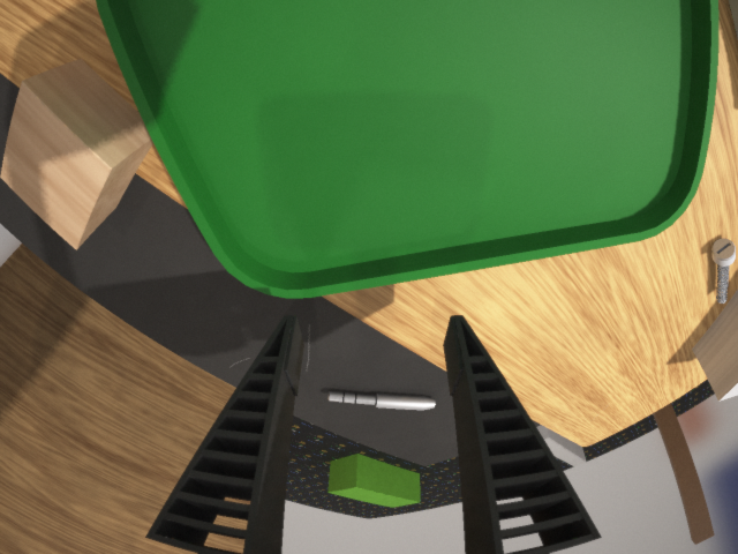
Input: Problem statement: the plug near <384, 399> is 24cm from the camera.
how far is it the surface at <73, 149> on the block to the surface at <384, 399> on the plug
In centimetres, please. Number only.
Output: 23.3
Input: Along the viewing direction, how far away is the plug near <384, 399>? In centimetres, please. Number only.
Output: 24
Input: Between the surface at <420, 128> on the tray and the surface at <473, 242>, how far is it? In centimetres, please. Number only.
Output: 5.8
